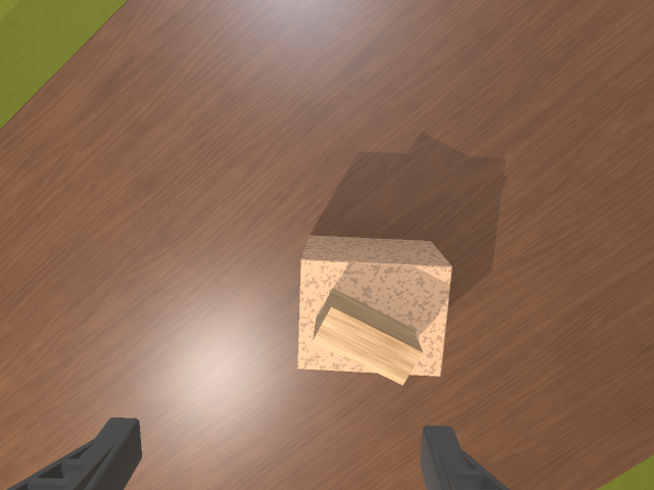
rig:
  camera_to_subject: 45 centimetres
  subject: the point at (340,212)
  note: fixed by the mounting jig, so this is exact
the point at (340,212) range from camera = 45 centimetres
